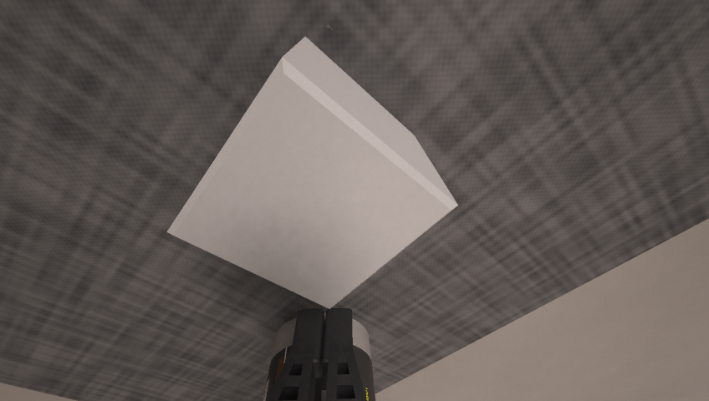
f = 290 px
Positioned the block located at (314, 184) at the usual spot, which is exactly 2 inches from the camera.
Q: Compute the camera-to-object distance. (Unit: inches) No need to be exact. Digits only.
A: 2
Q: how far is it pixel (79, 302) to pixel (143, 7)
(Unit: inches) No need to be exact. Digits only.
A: 5
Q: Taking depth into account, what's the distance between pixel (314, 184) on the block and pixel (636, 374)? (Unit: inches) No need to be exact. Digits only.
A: 11
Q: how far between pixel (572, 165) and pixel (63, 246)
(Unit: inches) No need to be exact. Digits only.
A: 7
